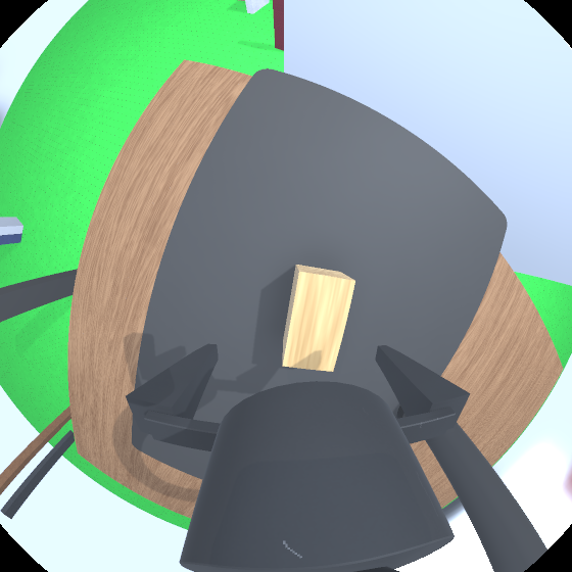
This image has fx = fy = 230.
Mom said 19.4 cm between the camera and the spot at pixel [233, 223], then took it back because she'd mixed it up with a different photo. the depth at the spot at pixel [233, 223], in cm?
23.5

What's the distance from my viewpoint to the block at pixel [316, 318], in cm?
19.8

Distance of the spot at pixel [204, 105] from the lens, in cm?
20.7

